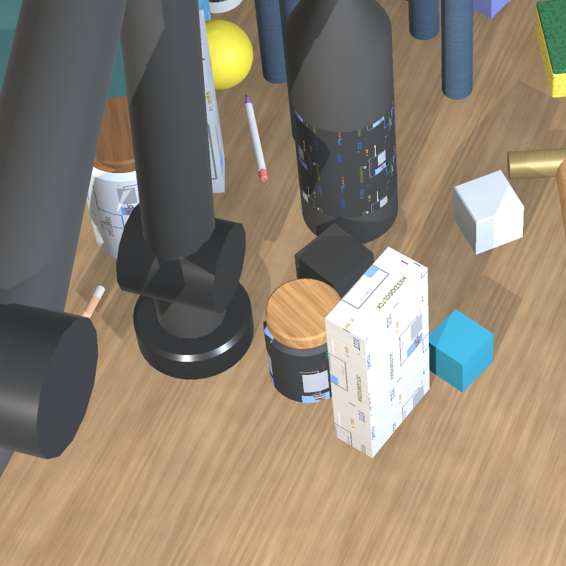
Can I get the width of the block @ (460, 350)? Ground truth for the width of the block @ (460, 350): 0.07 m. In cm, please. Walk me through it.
Physical size = 7.0 cm, as given
There's nothing to calculate: the width is 7.0 cm.
